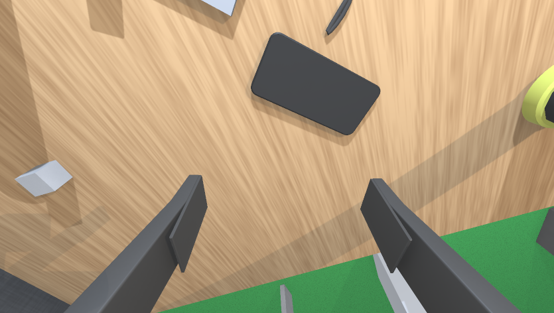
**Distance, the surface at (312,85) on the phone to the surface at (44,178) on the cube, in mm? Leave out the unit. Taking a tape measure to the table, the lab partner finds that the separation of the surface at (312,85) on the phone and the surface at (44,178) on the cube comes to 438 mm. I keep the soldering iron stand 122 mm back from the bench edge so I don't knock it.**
438

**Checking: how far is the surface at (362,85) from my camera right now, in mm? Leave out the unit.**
308

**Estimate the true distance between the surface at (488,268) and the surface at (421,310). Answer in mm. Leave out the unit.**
1748

